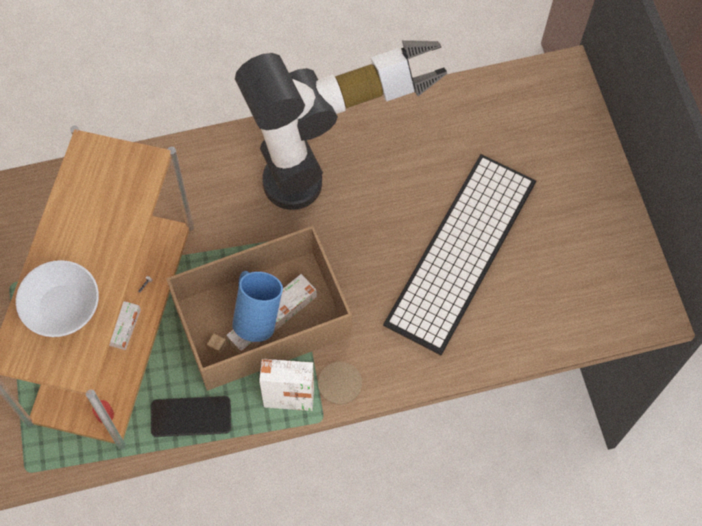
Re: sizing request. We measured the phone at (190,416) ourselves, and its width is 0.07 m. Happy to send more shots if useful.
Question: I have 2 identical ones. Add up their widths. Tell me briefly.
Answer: That comes to 0.14 m.

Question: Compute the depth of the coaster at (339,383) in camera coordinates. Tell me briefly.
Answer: Seen from the camera, the coaster at (339,383) lies at a depth of 2.36 m.

